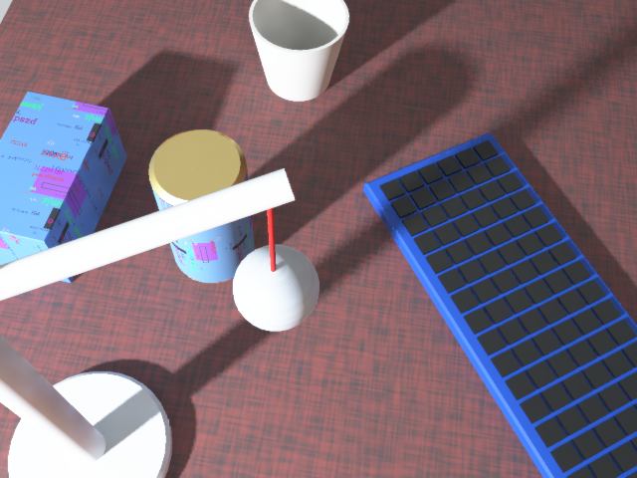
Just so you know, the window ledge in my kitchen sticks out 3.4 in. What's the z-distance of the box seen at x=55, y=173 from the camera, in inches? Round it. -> About 21 in
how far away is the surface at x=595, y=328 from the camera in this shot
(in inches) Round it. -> About 21 in
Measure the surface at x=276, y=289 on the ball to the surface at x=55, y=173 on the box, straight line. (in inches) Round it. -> About 11 in
